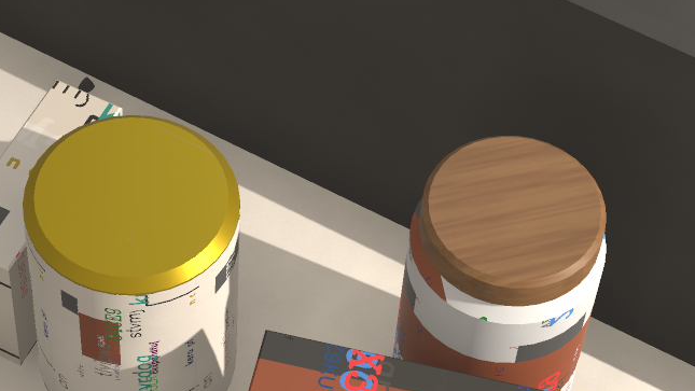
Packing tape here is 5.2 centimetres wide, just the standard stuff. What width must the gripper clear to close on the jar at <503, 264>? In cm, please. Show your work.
Depth ≈ 77.0 cm
Edge pixels: (410, 236), (599, 277)
Span in pixels = sqrt((599 - 410)^2 + (277 - 236)^2) = 193 px
Focal length ≈ 2320 px
Actual span = depth * span in pixels / focal length = 77.0 * 193 / 2320 = 6.4 cm
